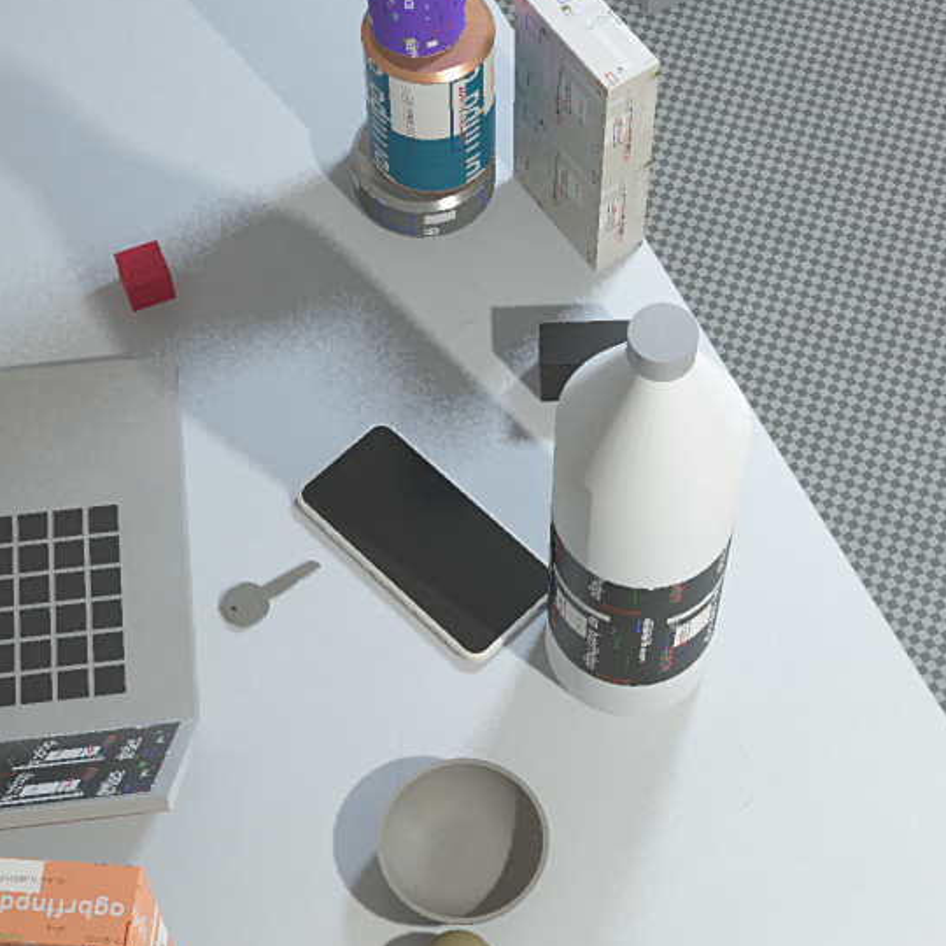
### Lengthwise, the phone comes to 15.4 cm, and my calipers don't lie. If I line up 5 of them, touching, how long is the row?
77 cm

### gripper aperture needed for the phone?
Approx. 7.4 cm

